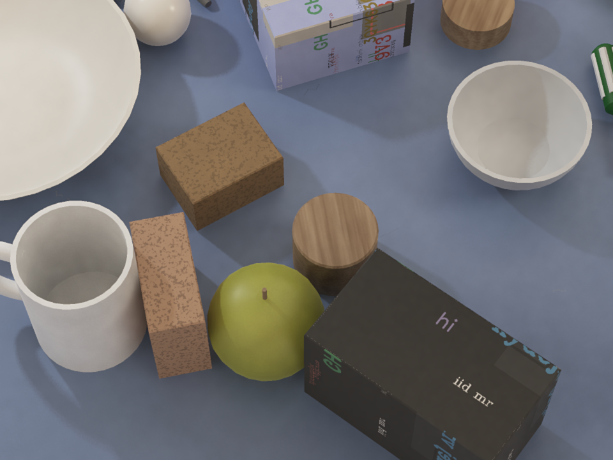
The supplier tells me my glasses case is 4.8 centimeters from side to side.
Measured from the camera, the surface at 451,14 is 96.6 centimeters away.
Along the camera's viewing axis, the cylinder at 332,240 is 86.9 centimeters out.
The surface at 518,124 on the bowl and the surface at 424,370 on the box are 22.3 centimeters apart.
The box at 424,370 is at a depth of 78.6 centimeters.
